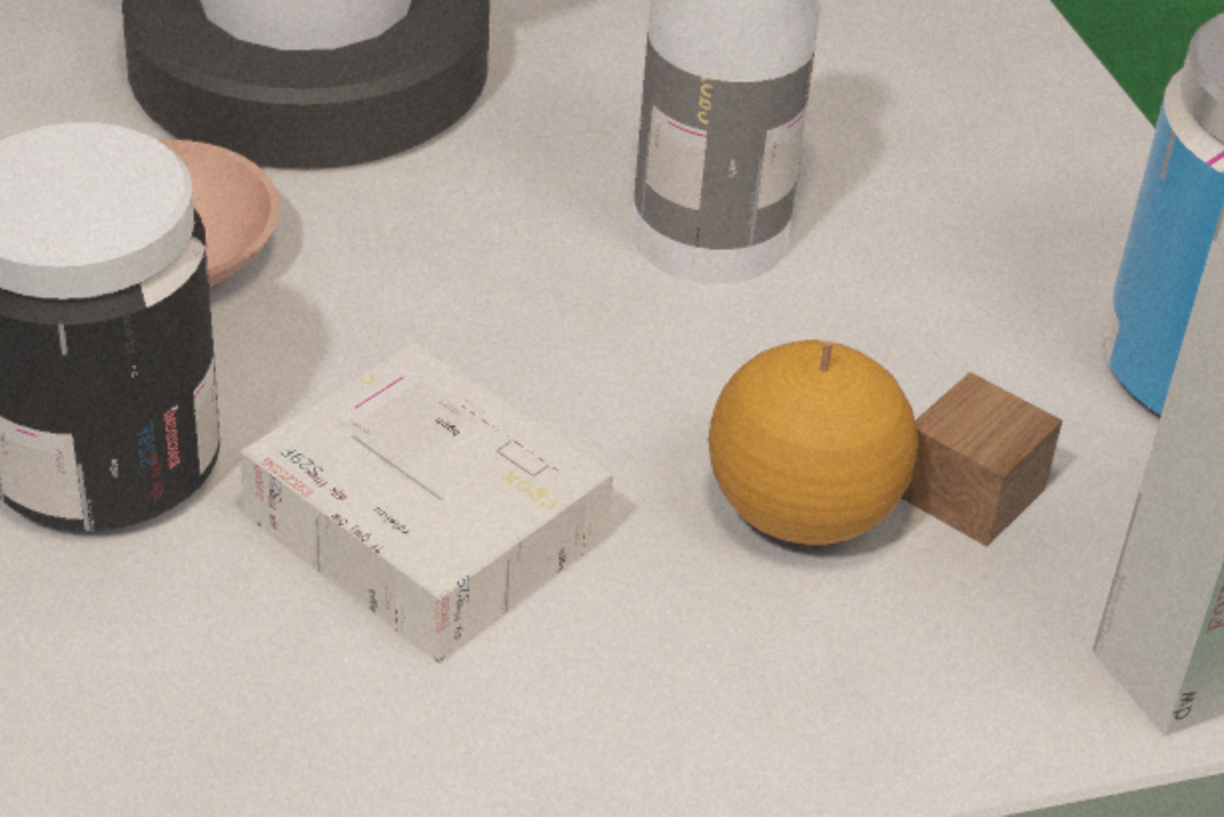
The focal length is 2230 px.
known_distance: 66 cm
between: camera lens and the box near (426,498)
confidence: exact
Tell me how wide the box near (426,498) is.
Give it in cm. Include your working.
Depth: about 66.0 cm, as given
Edges: (313, 406), (544, 583)
Apparent size = sqrt((544 - 313)^2 + (583 - 406)^2) = 291 px
True size = depth * apparent size / focal length = 66.0 * 291 / 2230 = 8.6 cm
